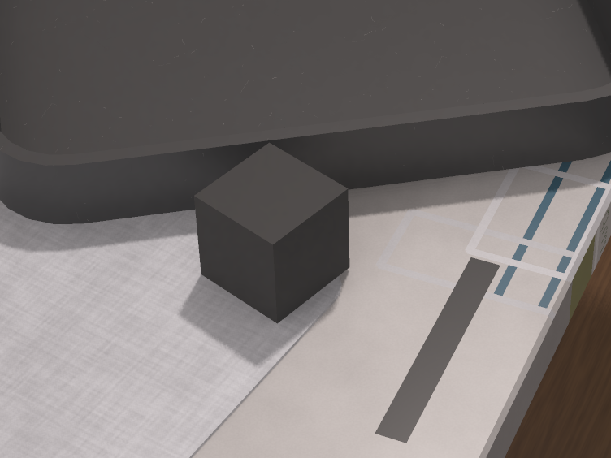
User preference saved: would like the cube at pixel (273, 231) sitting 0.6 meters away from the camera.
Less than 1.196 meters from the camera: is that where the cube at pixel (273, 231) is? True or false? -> True.
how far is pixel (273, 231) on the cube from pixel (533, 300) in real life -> 0.111 meters.
